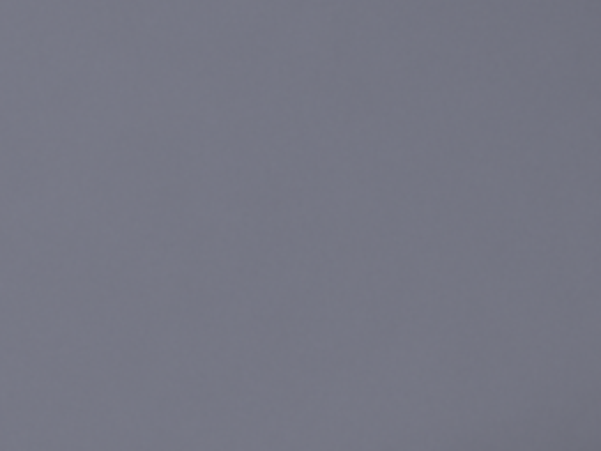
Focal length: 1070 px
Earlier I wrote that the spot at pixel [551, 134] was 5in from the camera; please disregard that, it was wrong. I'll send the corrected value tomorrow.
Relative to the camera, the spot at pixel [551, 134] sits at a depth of 6in.
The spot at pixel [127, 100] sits 6in from the camera.
